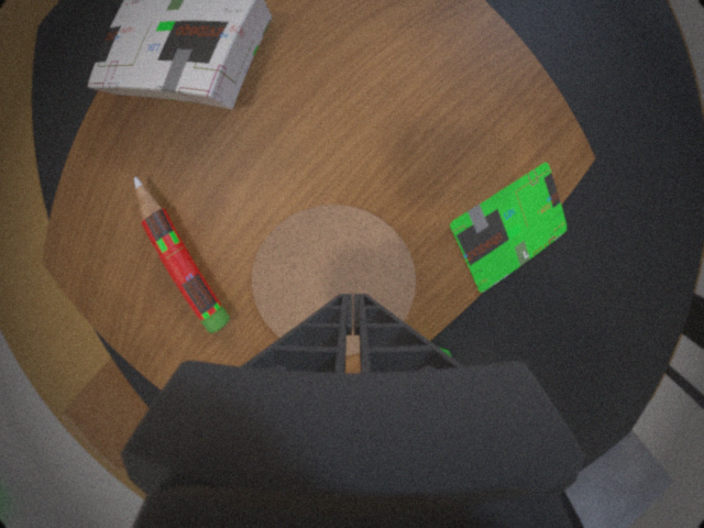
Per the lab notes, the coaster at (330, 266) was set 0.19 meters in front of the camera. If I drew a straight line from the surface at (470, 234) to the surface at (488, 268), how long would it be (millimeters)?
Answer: 36 mm
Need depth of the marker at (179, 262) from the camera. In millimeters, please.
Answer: 168 mm
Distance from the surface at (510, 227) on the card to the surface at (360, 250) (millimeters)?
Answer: 124 mm
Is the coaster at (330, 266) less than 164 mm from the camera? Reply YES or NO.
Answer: NO
